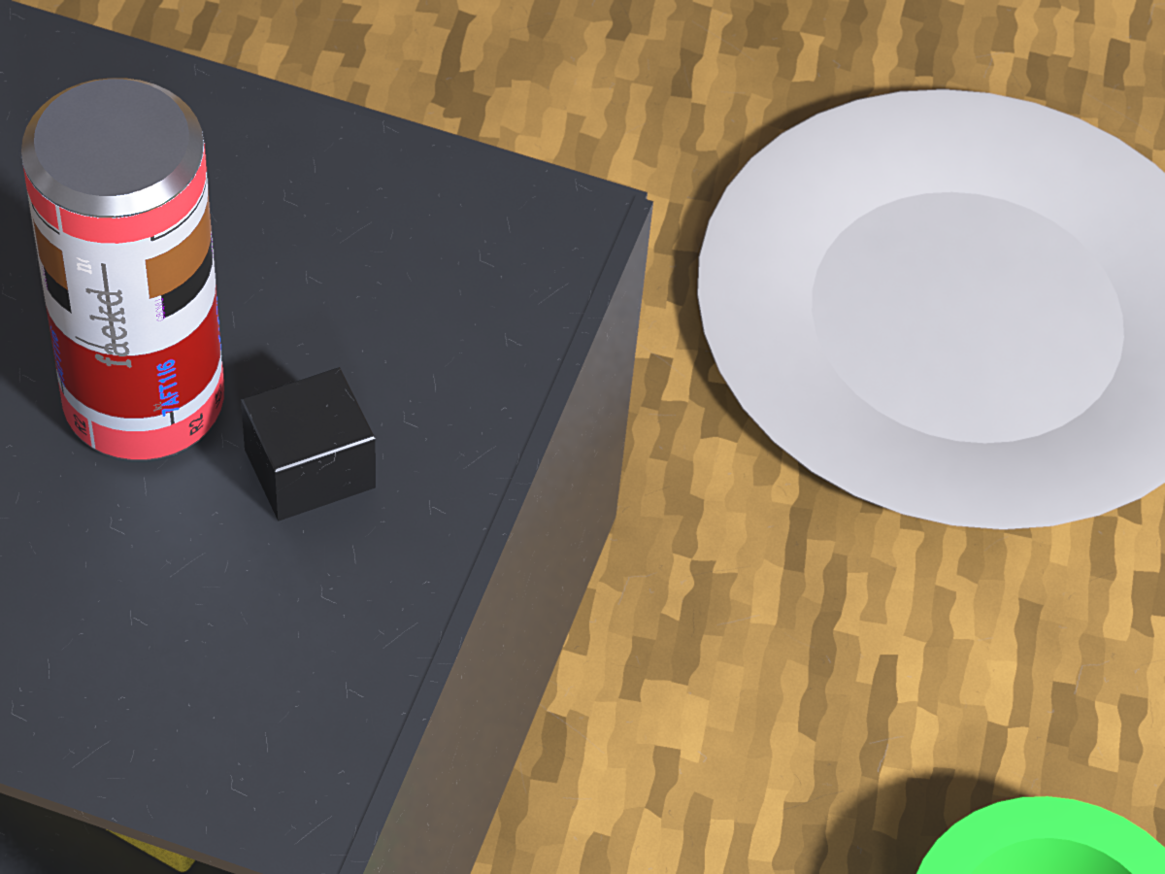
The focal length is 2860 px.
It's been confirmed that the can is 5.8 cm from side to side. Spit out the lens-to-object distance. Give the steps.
Actual size ≈ 5.8 cm (given)
Opposite edges: (42, 281), (212, 257)
Size in pixels = sqrt((212 - 42)^2 + (281 - 257)^2) = 172 px
Distance from the camera = focal length * actual size / size in pixels = 2860 * 5.8 / 172 = 96.4 cm
